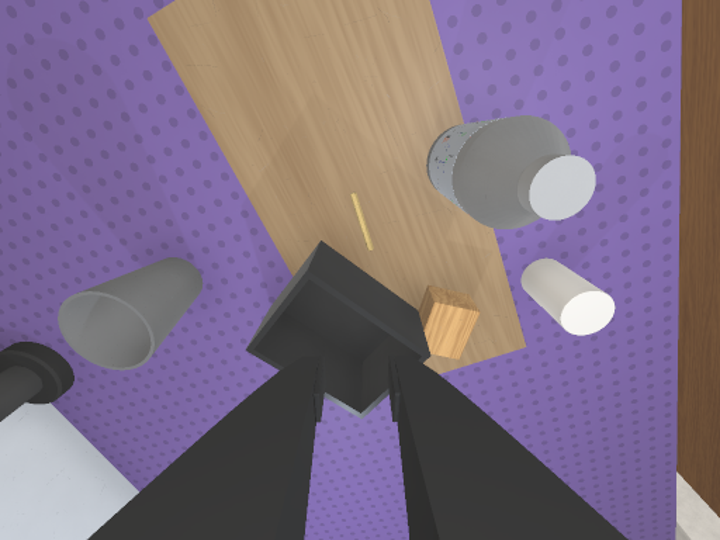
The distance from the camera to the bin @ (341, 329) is 381 mm.
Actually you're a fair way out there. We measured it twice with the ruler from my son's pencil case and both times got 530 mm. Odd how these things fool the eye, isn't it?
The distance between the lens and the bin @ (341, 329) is 530 mm.
